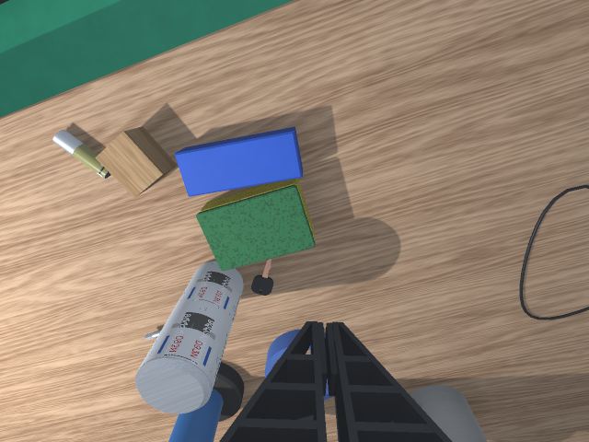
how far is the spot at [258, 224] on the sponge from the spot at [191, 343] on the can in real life About 106 mm.
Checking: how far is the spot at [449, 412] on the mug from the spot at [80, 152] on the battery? About 460 mm apart.
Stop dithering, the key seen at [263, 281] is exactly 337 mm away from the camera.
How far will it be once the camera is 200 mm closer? That would be 137 mm.
